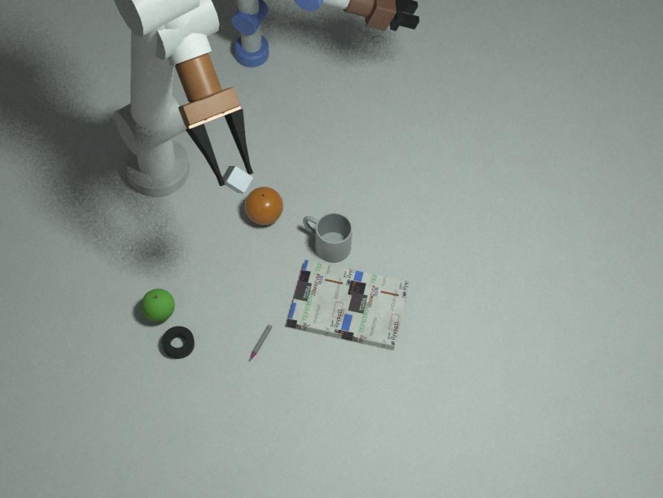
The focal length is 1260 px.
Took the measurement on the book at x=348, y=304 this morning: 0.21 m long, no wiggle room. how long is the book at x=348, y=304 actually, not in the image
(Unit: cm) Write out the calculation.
Physical size = 21.0 cm (from the question)
So the length is 21.0 cm.
